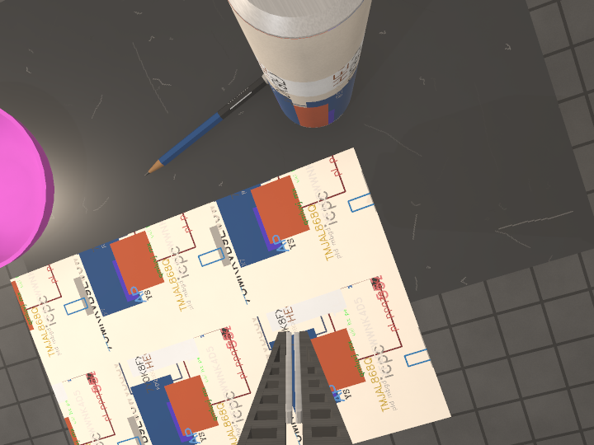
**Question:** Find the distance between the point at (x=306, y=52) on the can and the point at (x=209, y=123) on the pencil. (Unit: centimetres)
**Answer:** 13.7 cm

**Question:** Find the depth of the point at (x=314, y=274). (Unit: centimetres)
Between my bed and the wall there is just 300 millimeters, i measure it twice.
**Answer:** 24 cm

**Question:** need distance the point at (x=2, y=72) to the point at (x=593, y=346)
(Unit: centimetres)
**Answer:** 48.7 cm

